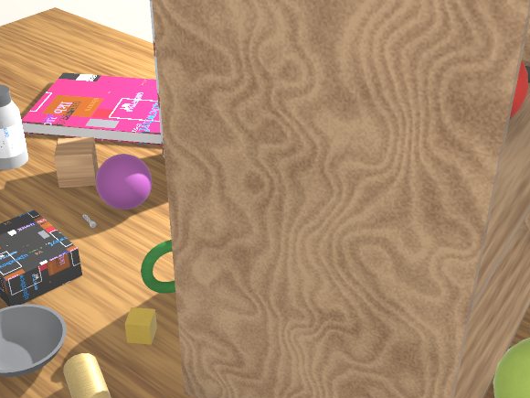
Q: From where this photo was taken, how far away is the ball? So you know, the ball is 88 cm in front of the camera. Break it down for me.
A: Distance: about 88.0 cm (from the question)
Answer: 88.0 cm
